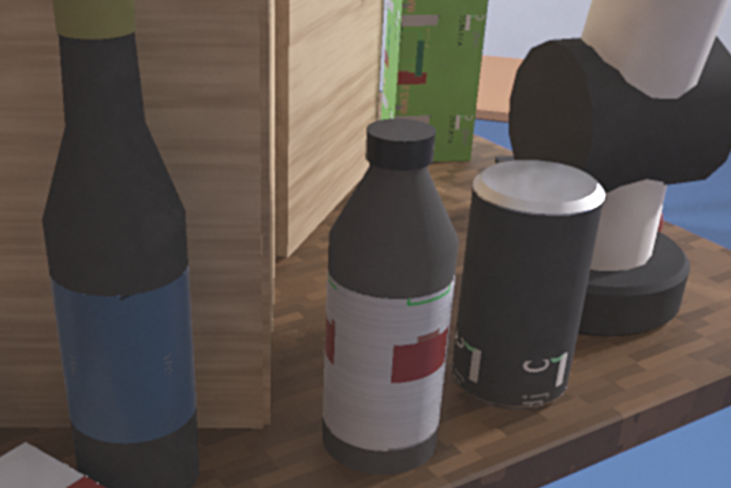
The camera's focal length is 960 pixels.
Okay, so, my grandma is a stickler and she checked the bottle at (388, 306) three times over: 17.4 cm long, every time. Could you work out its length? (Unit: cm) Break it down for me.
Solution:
Physical size = 17.4 cm (from the question)
So the length is 17.4 cm.
